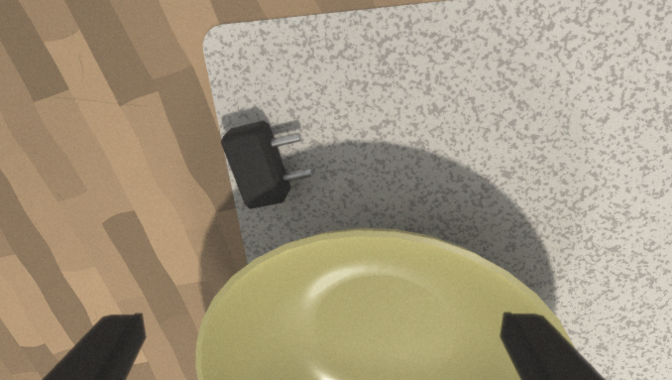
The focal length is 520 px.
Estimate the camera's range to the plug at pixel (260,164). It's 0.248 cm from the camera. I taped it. I think there's been a mix-up: it looks like 0.248 meters, not 0.248 cm.
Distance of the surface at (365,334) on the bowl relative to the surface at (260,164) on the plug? 0.121 meters
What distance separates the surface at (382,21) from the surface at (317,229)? 0.112 meters
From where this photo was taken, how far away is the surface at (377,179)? 0.261 meters
